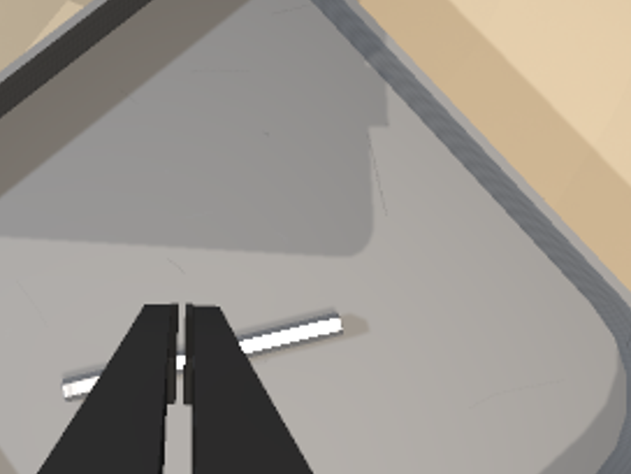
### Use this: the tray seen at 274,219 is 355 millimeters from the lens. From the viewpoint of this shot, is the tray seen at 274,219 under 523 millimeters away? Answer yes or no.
Yes.

